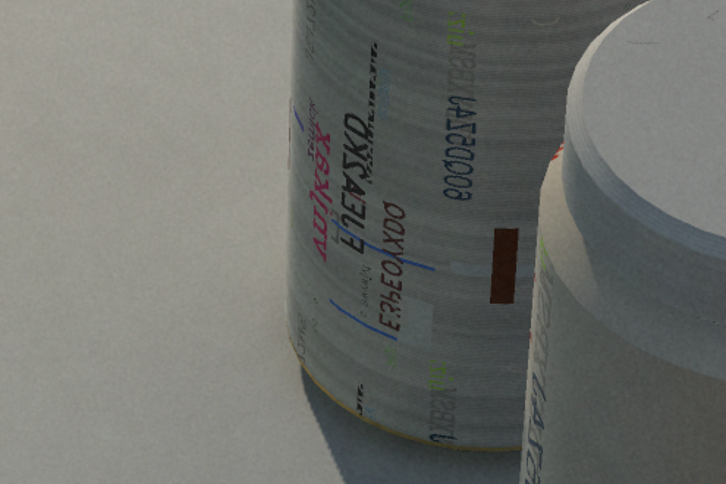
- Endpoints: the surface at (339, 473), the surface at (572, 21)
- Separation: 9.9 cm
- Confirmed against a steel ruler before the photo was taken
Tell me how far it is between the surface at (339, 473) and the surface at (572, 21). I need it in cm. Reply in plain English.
9.9 cm

